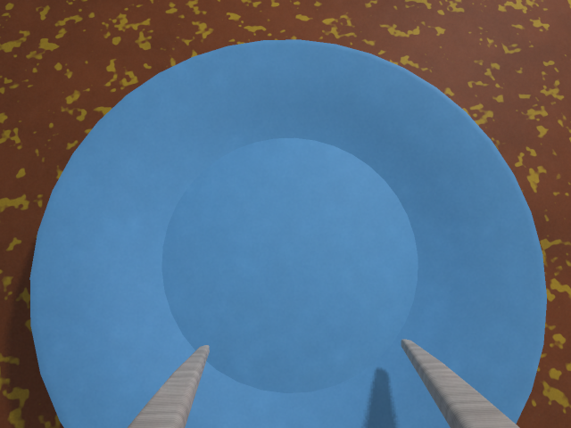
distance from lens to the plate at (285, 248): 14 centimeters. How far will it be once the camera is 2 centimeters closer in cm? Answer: 12
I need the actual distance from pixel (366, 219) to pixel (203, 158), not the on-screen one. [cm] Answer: 7.7
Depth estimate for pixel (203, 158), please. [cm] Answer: 14.9
